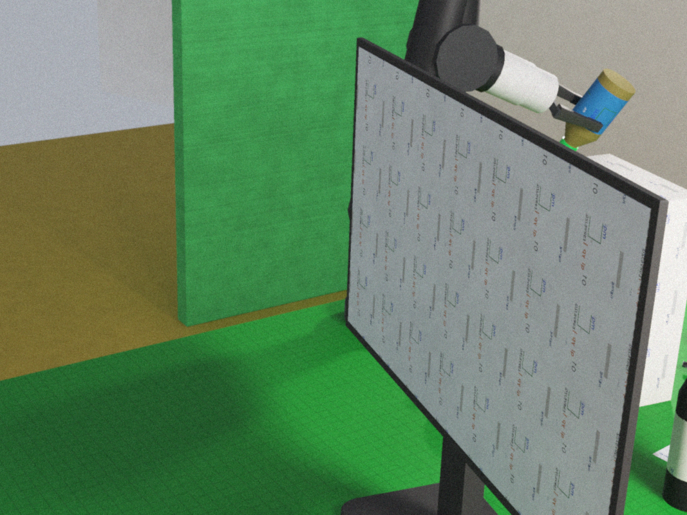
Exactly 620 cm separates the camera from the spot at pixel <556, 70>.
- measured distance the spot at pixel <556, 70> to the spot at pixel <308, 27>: 203.9 cm
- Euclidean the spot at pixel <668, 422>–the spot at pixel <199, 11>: 286.9 cm
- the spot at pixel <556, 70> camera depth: 620 cm
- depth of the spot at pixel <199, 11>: 431.1 cm
